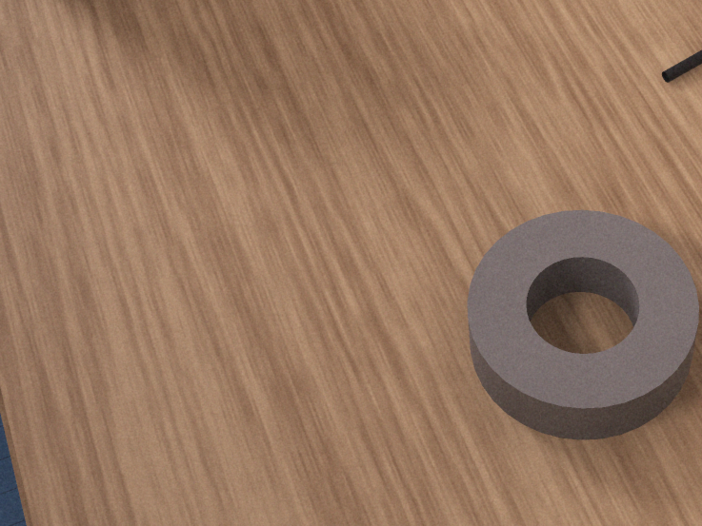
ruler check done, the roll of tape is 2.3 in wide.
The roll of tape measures 2.3 in across.
